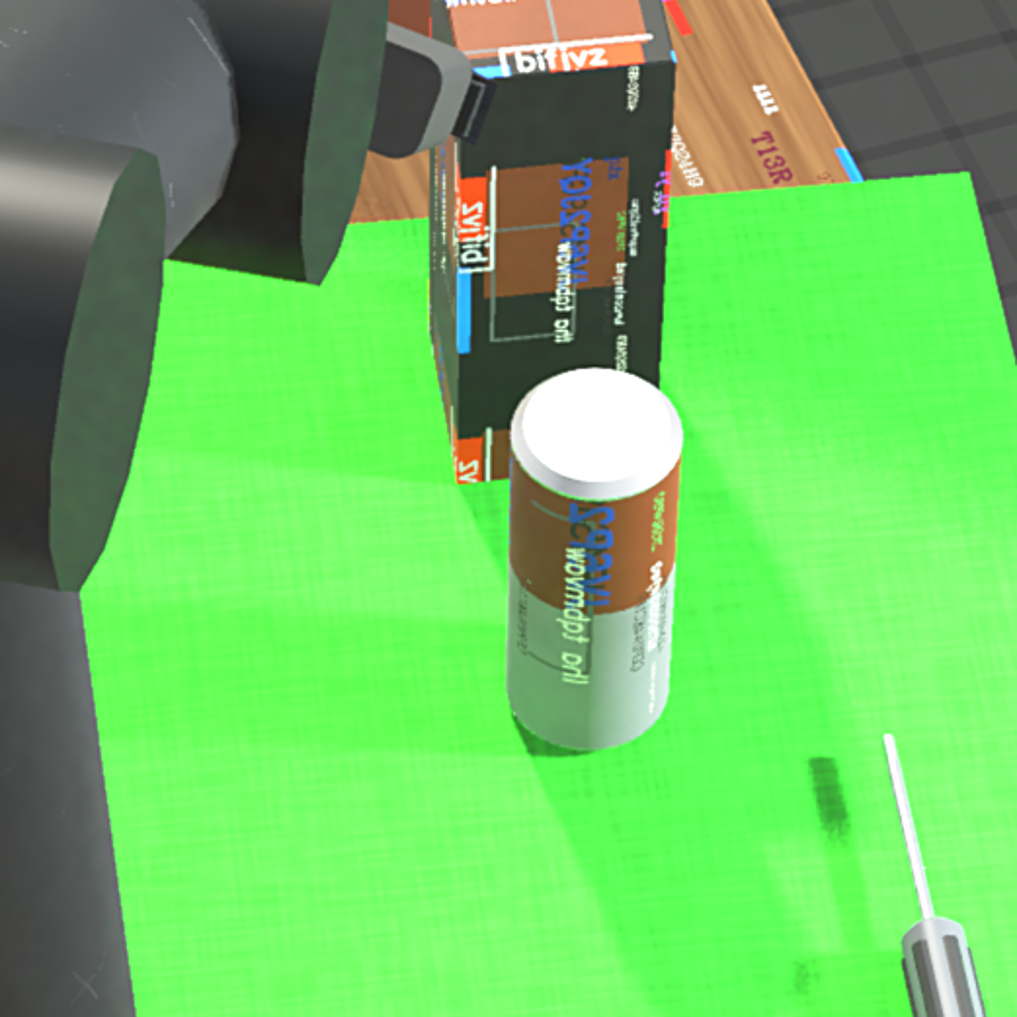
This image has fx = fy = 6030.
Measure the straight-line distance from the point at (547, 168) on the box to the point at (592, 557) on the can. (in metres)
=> ~0.13 metres.
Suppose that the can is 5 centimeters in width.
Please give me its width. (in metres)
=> 0.05 metres.
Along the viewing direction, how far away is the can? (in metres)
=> ~1.8 metres.
